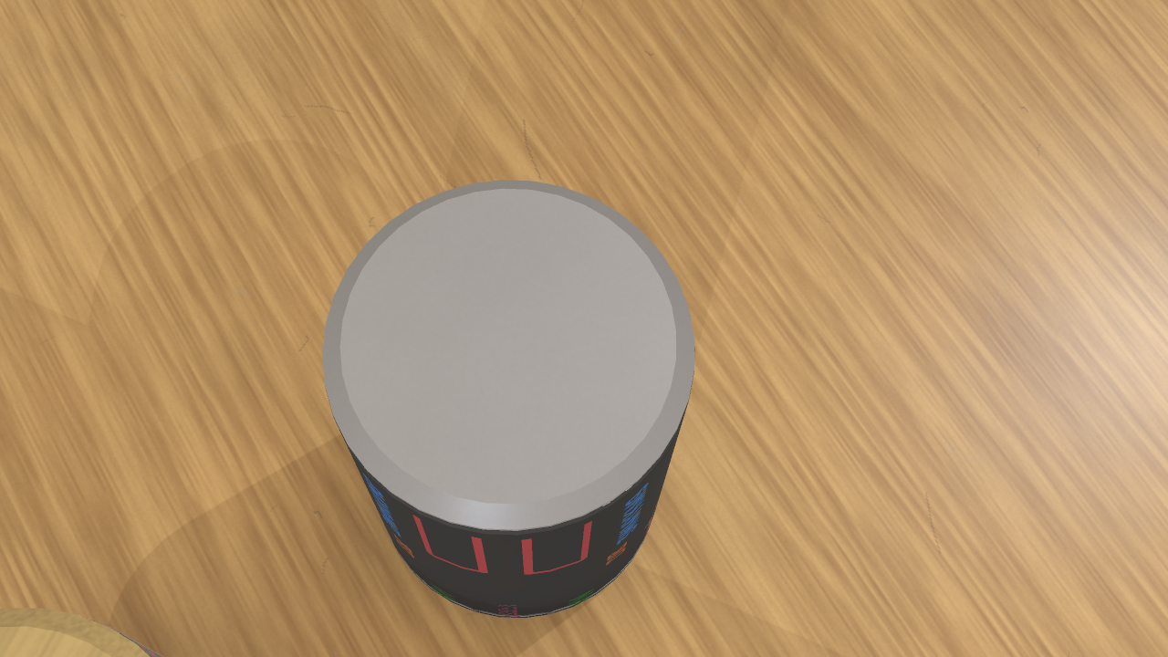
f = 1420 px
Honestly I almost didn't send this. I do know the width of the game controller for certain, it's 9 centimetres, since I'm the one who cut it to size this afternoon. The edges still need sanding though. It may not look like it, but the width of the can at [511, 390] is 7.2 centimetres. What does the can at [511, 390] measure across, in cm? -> 7.2 centimetres
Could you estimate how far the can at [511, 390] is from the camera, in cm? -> 27.6 centimetres
